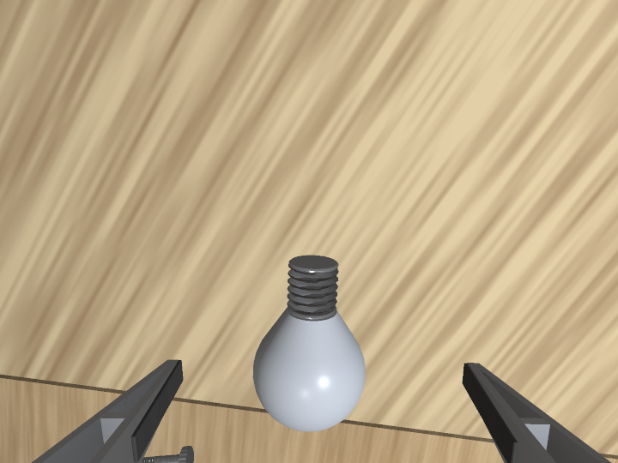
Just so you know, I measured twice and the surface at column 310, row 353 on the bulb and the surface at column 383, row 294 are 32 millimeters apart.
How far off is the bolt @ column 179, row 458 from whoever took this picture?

121 millimeters

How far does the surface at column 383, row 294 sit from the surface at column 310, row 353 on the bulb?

32 millimeters

